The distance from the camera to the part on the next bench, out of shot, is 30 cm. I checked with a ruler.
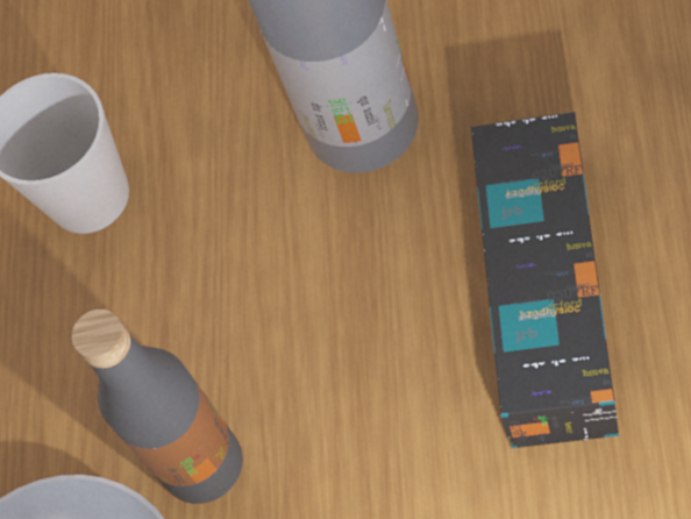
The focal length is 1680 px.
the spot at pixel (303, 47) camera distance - 110.4 cm
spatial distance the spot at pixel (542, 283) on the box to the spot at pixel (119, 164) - 33.9 cm
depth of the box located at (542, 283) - 111.5 cm
